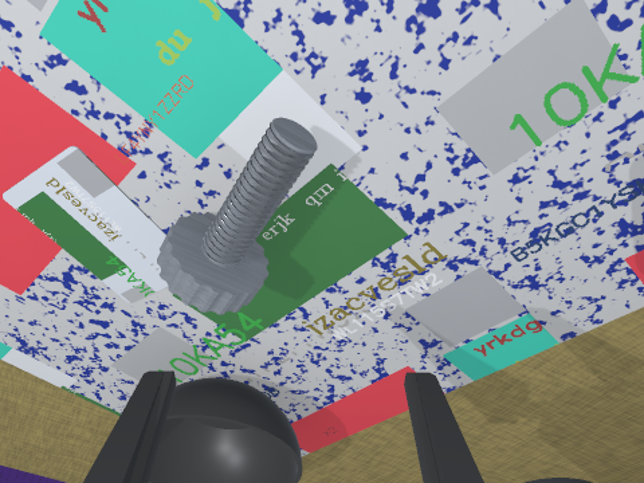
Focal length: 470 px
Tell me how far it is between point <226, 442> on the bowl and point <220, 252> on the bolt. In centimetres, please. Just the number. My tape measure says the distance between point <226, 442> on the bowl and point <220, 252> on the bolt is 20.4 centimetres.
20.4
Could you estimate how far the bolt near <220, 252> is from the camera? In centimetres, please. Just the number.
19.9
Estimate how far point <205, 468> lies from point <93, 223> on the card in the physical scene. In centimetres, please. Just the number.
20.4
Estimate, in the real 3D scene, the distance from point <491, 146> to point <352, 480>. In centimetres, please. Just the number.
32
